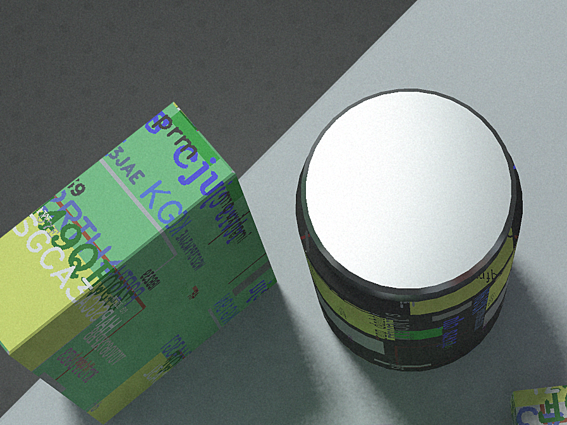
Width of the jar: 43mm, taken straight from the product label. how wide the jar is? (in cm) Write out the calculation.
Real size ≈ 4.3 cm (as stated)
No estimate is needed, so the answer is 4.3 cm.
